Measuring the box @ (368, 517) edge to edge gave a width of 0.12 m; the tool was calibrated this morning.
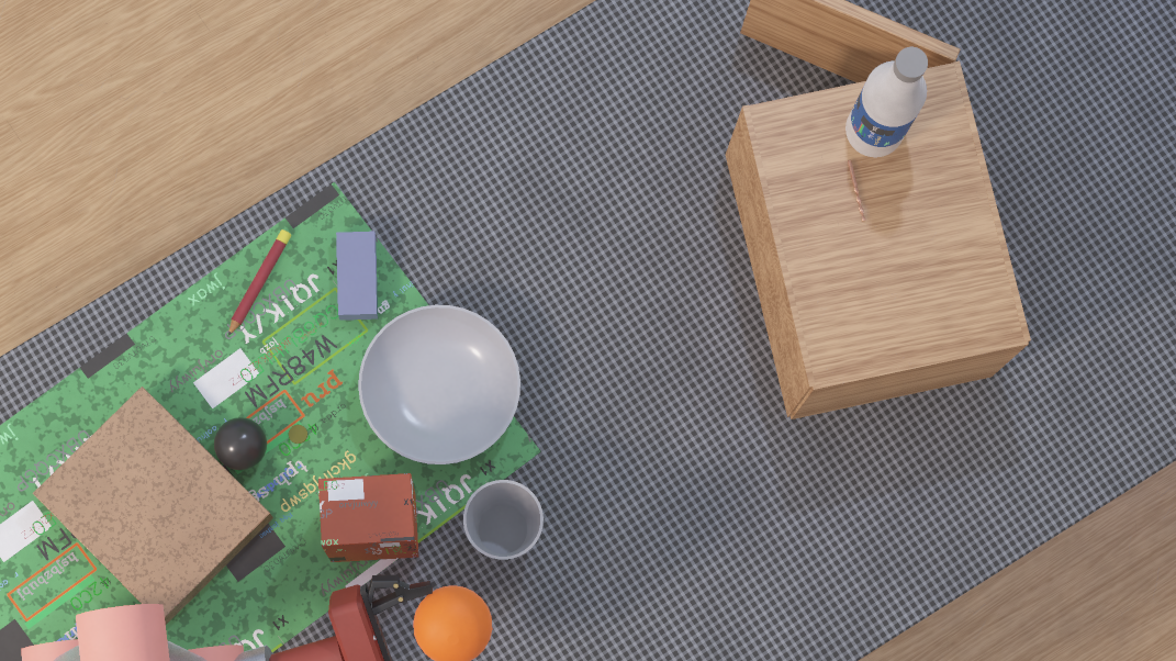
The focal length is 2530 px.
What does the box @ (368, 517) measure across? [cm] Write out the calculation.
Actual size ≈ 12.0 cm (as stated)
So the width is 12.0 cm.
